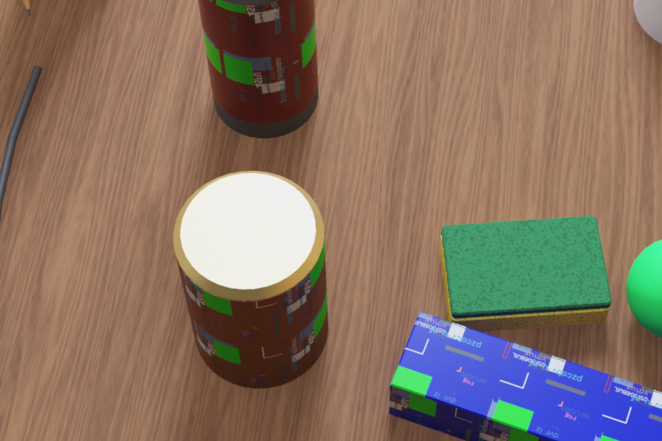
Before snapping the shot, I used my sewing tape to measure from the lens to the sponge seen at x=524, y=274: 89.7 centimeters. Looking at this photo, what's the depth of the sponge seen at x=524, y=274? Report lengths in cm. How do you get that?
Depth = 89.7 cm (as stated)
No estimate is needed, so the answer is 89.7 cm.
